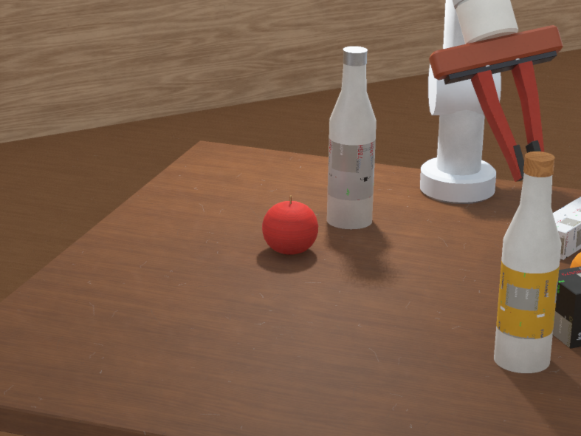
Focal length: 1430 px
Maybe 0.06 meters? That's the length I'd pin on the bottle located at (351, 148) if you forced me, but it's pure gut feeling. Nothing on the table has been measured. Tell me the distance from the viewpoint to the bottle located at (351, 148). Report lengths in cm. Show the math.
Actual size ≈ 23.6 cm
Edges: (348, 228), (355, 47)
Size in the image = √((355 − 348)² + (228 − 47)²) = 181 px
Depth = focal length × actual size ÷ size in the image = 1430 × 23.6 ÷ 181 = 186.5 cm
